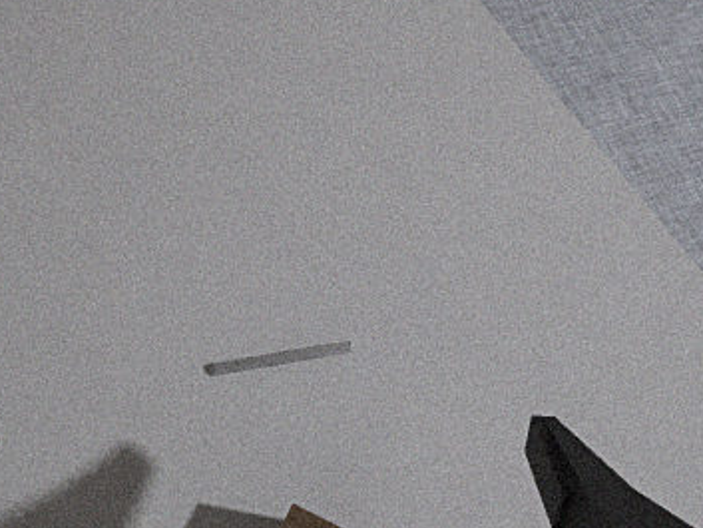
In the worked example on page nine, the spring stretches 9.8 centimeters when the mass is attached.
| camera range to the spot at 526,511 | 24.8 centimeters. |
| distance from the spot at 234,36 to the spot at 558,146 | 14.1 centimeters. |
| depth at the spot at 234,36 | 32.5 centimeters. |
